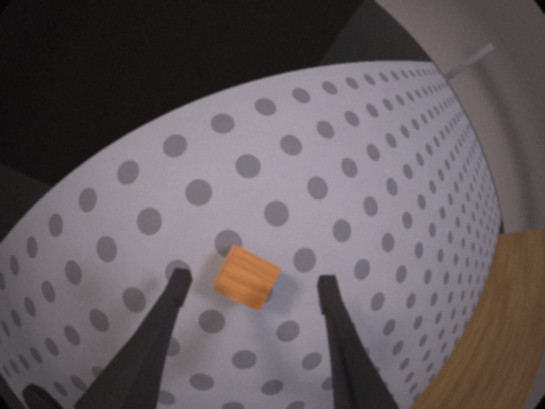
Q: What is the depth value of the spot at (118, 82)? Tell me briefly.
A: The depth is 362 mm.
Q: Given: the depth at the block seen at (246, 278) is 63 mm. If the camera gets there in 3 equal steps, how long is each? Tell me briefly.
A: That comes to 21 mm.
